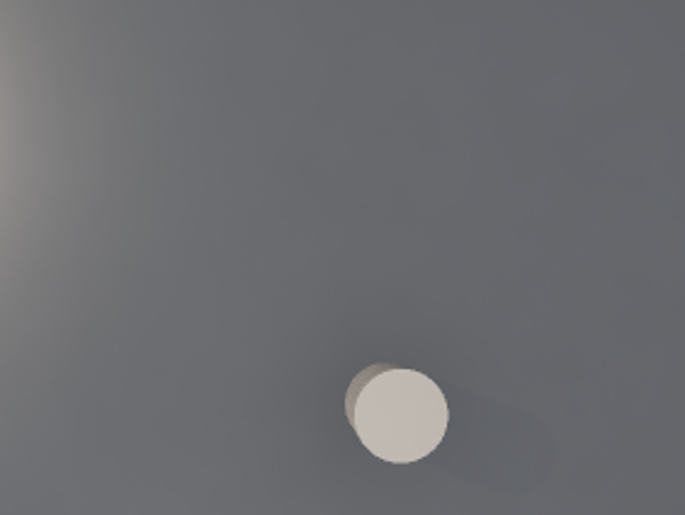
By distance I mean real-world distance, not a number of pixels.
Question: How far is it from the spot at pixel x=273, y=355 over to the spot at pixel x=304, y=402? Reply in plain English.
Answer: Just about 20 mm.

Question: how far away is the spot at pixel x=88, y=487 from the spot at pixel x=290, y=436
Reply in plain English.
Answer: About 75 mm apart.

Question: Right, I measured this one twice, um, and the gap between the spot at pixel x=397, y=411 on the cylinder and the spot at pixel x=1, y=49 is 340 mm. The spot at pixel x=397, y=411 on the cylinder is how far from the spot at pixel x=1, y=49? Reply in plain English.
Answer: 340 mm

